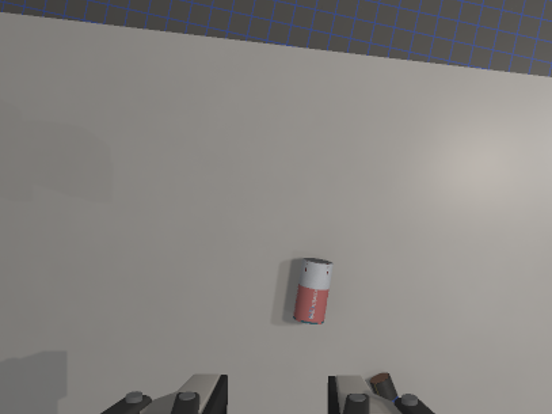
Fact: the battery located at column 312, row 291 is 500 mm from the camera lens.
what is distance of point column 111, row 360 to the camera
approx. 555 mm
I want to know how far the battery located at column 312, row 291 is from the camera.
500 mm
